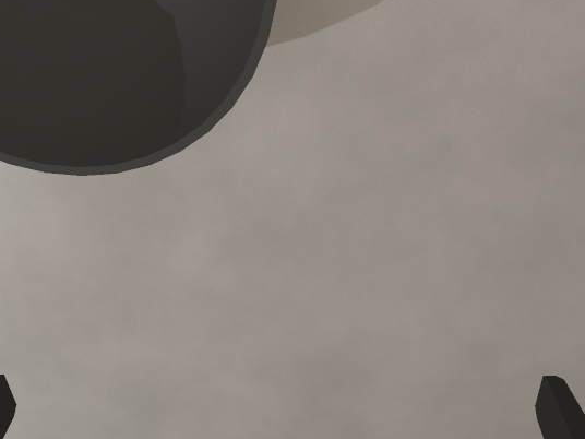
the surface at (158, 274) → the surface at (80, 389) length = 3.5 inches
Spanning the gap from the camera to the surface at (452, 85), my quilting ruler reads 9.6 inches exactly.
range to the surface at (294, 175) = 10.6 inches
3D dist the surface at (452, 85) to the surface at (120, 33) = 5.1 inches
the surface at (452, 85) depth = 9.6 inches
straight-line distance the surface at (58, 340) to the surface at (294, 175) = 6.3 inches
